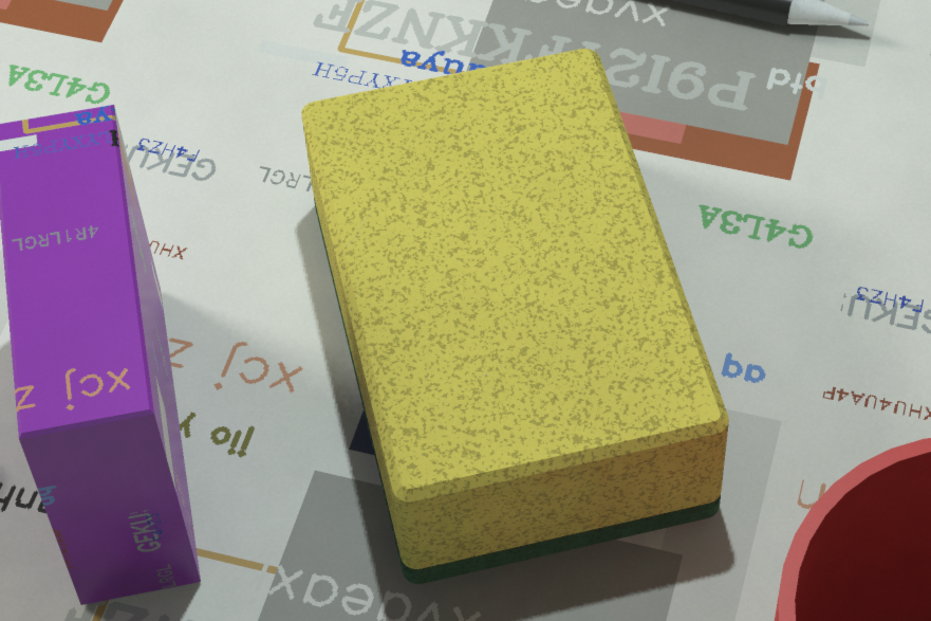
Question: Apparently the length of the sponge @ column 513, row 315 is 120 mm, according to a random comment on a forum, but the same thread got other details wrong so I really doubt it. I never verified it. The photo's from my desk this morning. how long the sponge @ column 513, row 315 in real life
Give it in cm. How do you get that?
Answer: Depth ≈ 51.6 cm
Edges: (464, 72), (578, 547)
Apparent span = √((578 − 464)² + (547 − 72)²) = 488 px
Focal length ≈ 2210 px
Actual span = depth × apparent span ÷ focal length = 51.6 × 488 ÷ 2210 = 11.4 cm
